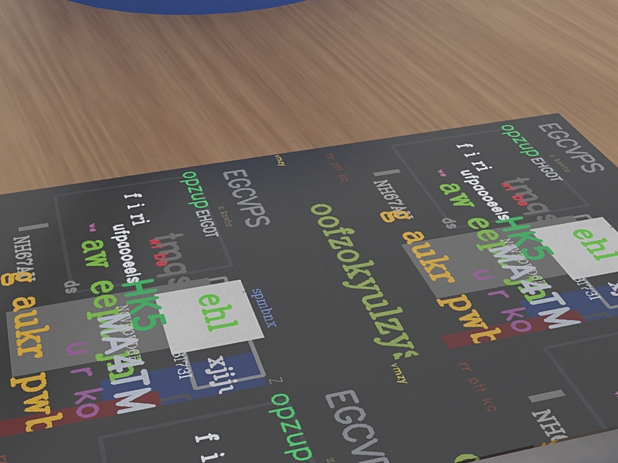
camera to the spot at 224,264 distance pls 30 cm.
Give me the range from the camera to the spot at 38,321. 27.8 cm.
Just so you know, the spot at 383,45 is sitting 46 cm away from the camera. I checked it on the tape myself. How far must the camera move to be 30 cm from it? 16 cm.
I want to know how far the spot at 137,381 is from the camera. 25.6 cm.
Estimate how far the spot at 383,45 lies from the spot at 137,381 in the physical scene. 24.5 cm.
